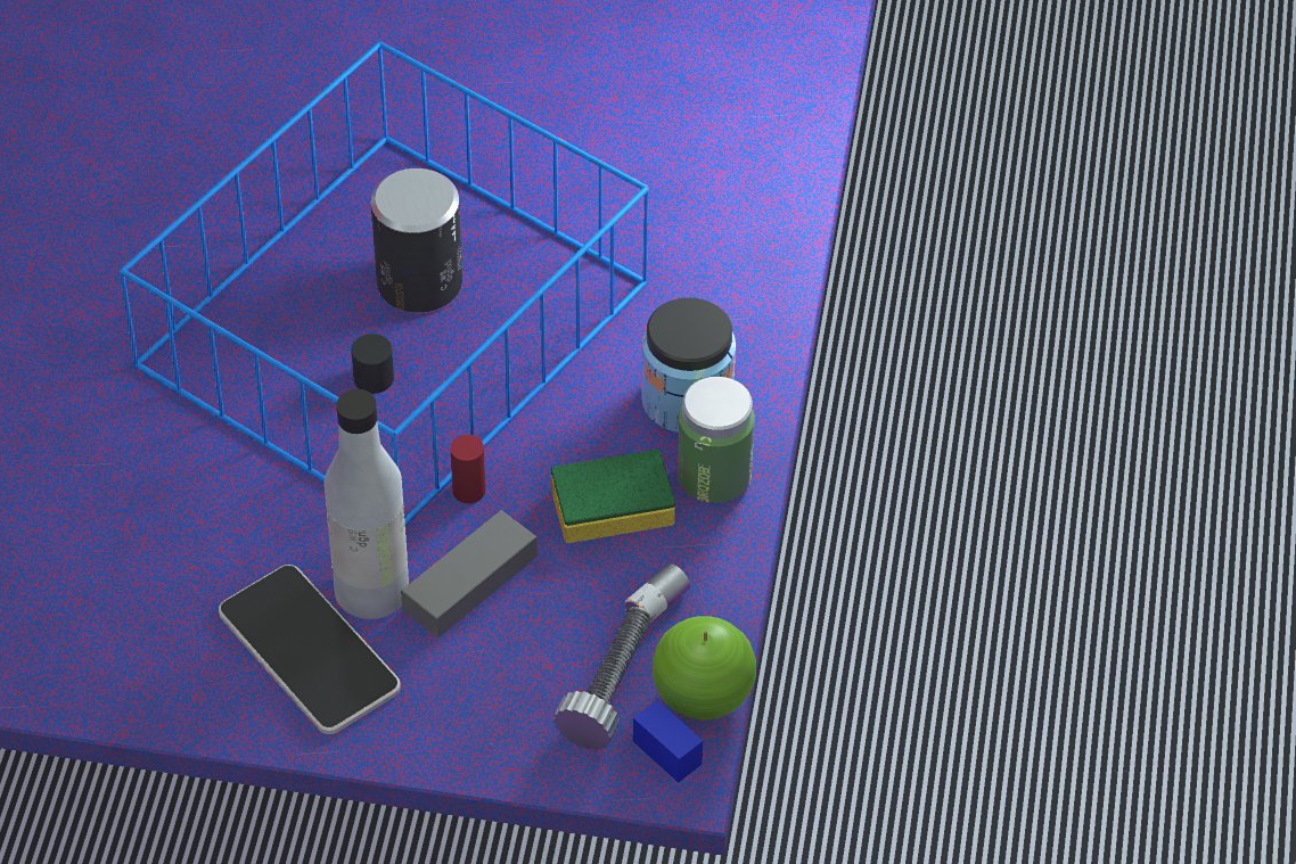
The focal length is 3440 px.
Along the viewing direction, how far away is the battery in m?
2.73
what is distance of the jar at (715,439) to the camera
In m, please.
2.75
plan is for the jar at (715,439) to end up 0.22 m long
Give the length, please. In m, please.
0.11
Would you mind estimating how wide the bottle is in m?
0.06
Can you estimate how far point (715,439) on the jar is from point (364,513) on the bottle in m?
0.3
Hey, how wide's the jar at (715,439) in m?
0.06
